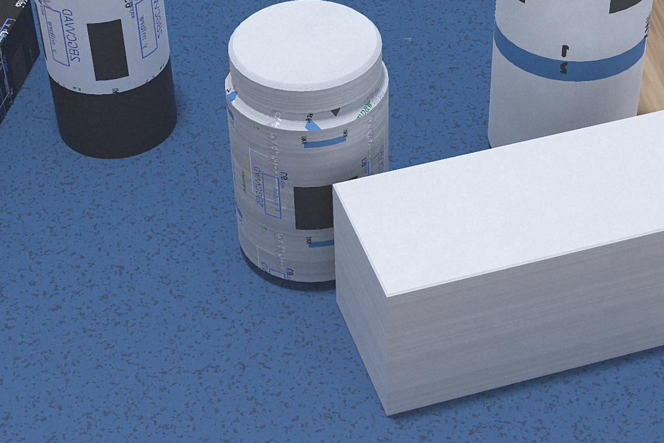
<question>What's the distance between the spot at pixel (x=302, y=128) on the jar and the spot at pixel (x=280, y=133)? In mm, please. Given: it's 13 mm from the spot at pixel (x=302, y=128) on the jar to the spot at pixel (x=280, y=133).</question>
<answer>13 mm</answer>
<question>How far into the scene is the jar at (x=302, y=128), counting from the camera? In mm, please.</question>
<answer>approx. 800 mm</answer>
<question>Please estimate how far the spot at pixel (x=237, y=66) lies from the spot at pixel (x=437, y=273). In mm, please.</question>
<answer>approx. 159 mm</answer>
